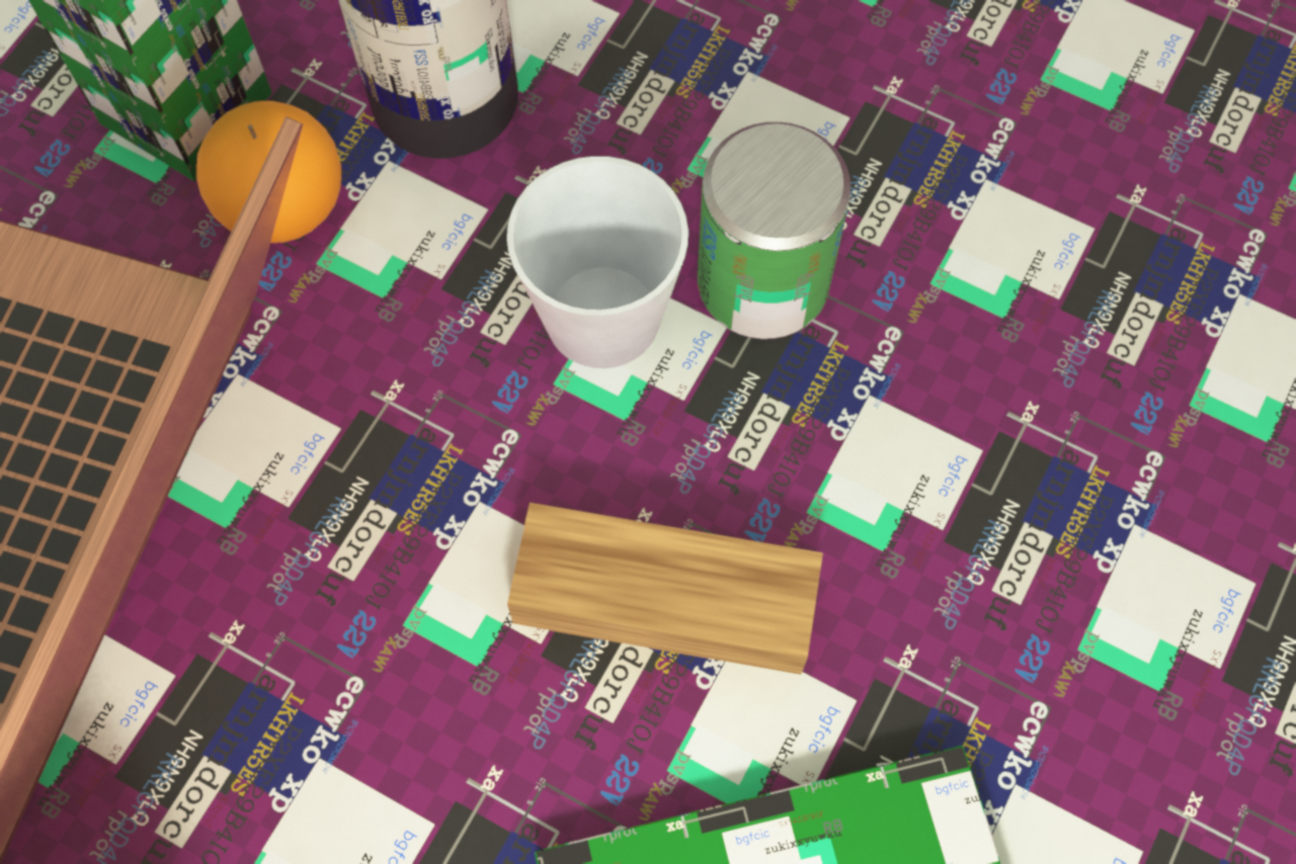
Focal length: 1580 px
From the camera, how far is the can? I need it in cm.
77.9 cm.
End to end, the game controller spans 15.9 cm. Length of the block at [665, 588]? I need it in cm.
15 cm.
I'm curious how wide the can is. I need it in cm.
7 cm.
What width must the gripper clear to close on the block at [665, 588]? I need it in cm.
6.1 cm.
